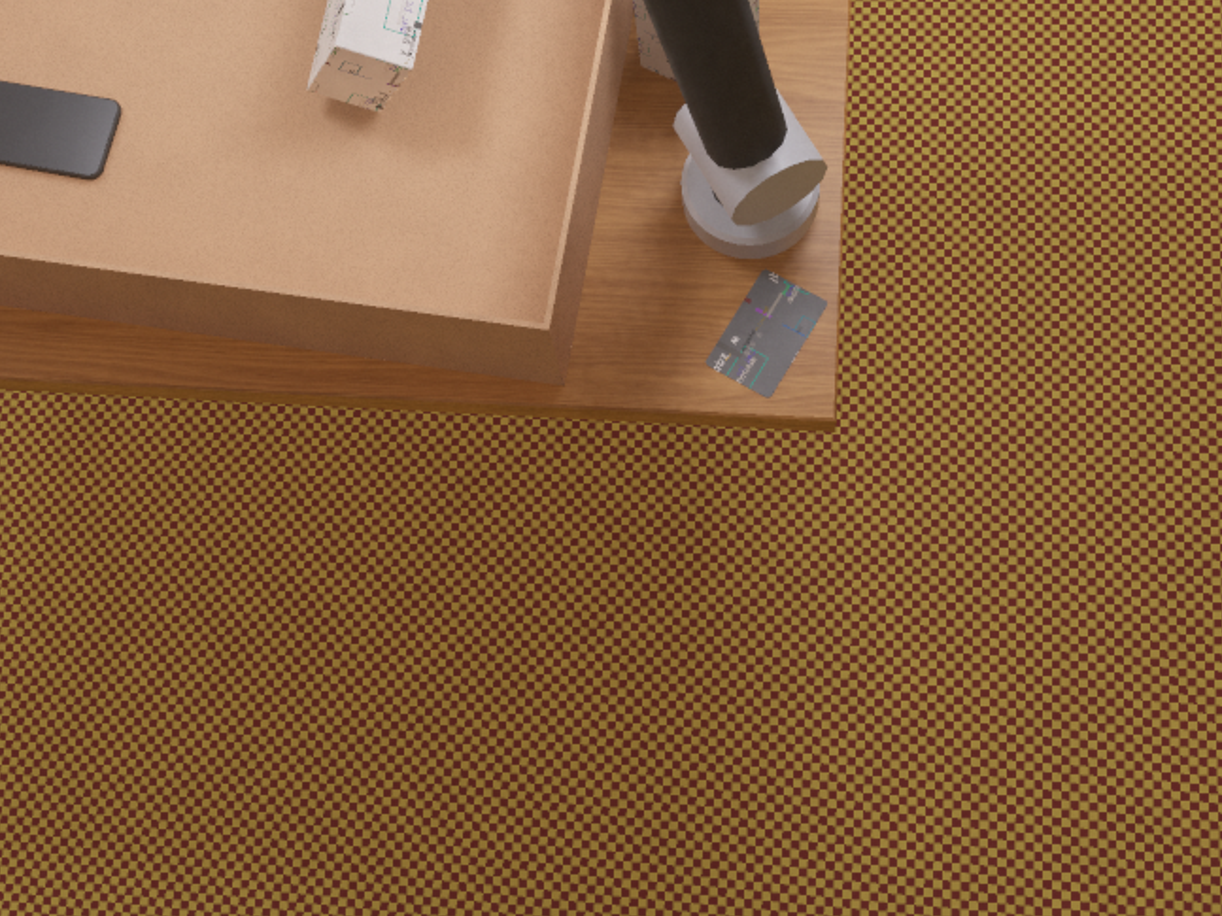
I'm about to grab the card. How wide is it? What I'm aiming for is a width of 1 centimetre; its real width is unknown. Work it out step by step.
Distance from the camera ≈ 153.2 cm
Edge pixels: (735, 313), (797, 352)
Apparent size = √((797 - 735)² + (352 - 313)²) = 73 px
Focal length ≈ 2110 px
Actual size = distance from the camera × apparent size / focal length = 153.2 × 73 / 2110 = 5.3 cm
